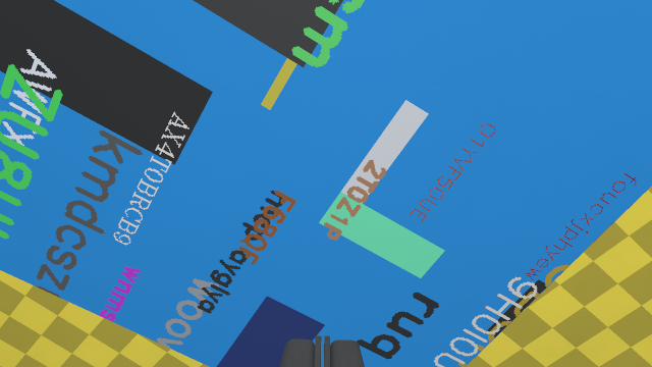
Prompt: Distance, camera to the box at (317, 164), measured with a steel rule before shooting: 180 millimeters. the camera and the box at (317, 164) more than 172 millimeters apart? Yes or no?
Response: yes

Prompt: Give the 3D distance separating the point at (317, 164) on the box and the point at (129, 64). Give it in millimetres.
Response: 69 millimeters

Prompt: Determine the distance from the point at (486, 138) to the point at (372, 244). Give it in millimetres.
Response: 56 millimeters

